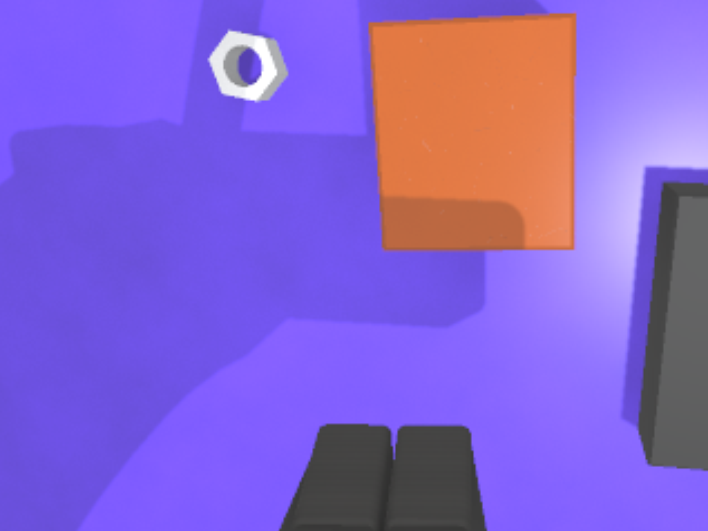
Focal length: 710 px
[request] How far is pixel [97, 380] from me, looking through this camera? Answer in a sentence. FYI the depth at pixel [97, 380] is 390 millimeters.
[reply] Relative to the camera, pixel [97, 380] sits at a depth of 390 millimeters.
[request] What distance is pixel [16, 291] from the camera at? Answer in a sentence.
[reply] The z-distance from the camera to pixel [16, 291] is 388 millimeters.
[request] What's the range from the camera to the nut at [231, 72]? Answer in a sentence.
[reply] The camera is separated from the nut at [231, 72] by 322 millimeters.
